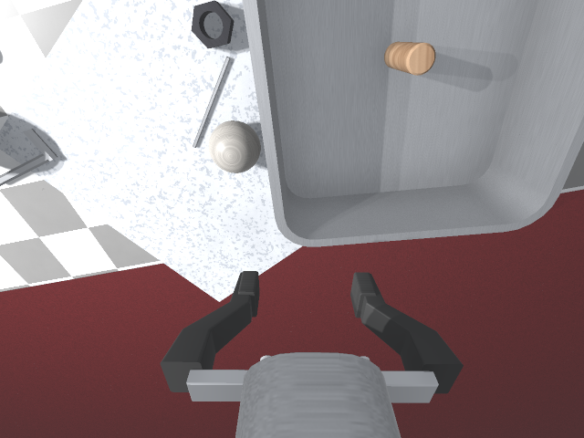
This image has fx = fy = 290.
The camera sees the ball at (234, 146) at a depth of 22.1 cm.
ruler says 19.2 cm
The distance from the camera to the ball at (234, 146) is 19.2 cm.
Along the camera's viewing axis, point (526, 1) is 17.8 cm out.
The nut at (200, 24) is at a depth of 17.8 cm.
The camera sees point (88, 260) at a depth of 29 cm.
